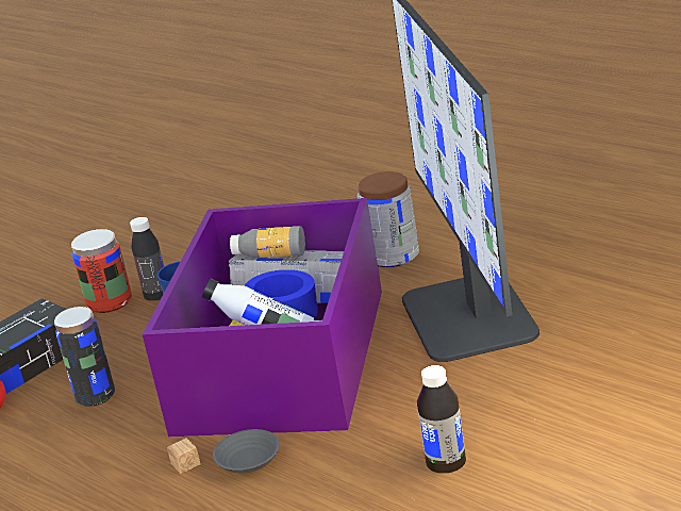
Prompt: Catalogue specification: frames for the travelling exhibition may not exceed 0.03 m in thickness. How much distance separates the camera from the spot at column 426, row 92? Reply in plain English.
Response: The scene depth at the spot at column 426, row 92 is 1.97 m.

